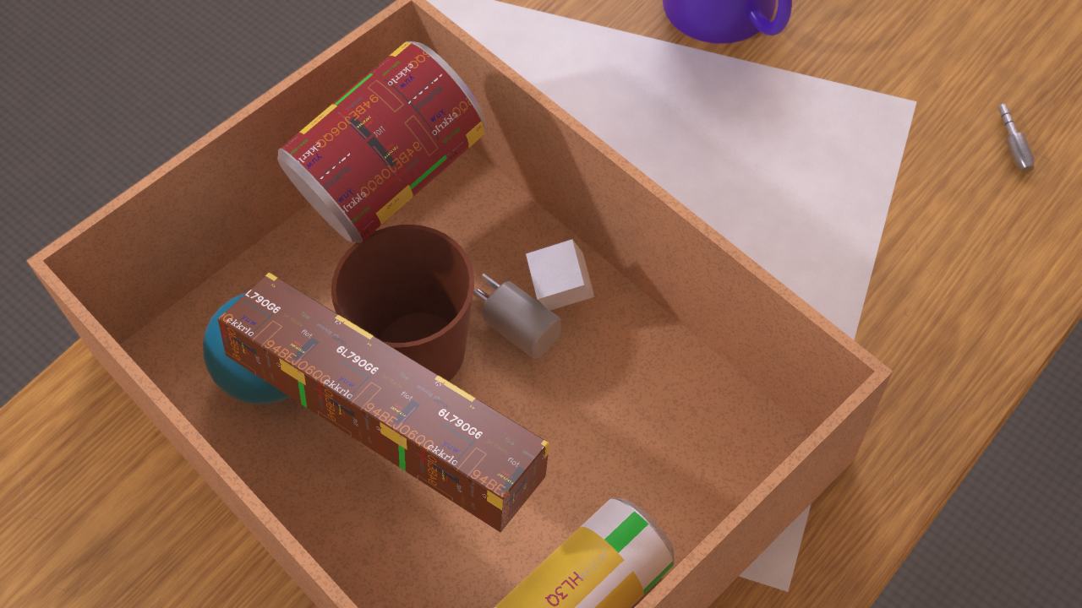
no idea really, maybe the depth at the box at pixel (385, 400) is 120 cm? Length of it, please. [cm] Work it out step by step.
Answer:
Distance from the camera ≈ 73.2 cm
Endpoints: (237, 302), (531, 492)
Size in pixels = √((531 − 237)² + (492 − 302)²) = 350 px
Focal length ≈ 1300 px
Real size = distance from the camera × size in pixels / focal length = 73.2 × 350 / 1300 = 19.7 cm
